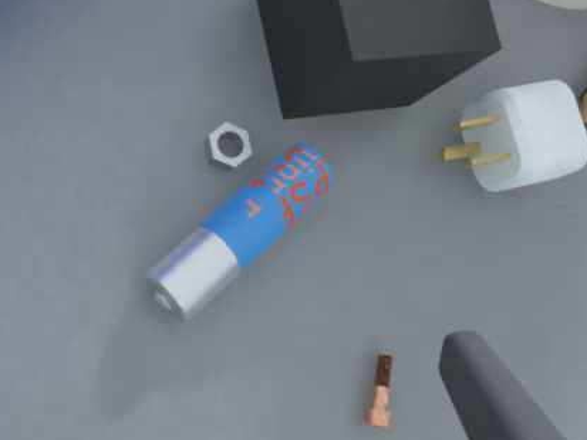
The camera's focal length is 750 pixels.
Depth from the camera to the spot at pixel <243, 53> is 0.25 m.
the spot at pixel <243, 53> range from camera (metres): 0.25
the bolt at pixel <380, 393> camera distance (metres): 0.238
